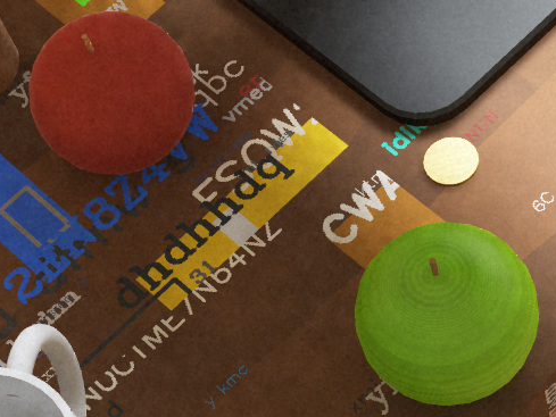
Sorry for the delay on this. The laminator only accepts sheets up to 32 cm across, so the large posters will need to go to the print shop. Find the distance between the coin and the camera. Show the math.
Physical size ≈ 2.4 cm
Endpoints: (423, 161), (478, 161)
Size in the image = 478 - 423 = 55 px
Focal length ≈ 1960 px
Distance = focal length × physical size / size in the image = 1960 × 2.4 / 55 = 85.5 cm
